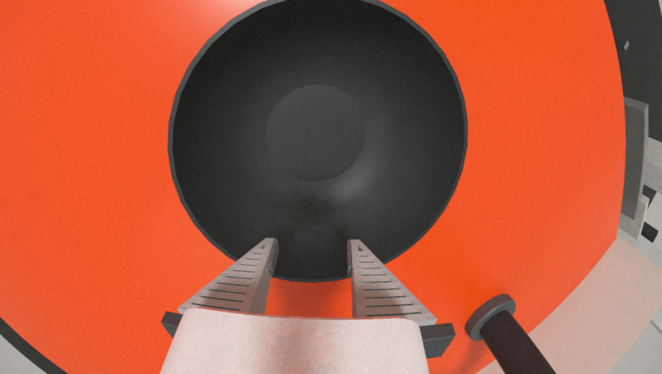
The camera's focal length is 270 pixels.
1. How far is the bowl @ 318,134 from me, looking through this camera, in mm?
189 millimeters
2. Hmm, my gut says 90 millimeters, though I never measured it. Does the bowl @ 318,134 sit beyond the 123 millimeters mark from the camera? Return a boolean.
True
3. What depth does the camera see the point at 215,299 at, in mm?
84 millimeters
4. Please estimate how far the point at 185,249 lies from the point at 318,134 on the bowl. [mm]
151 millimeters
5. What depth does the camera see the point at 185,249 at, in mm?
211 millimeters
